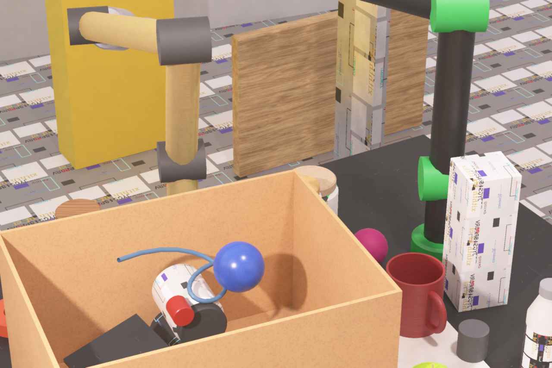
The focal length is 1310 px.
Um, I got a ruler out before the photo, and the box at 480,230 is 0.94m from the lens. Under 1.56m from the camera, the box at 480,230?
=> Yes
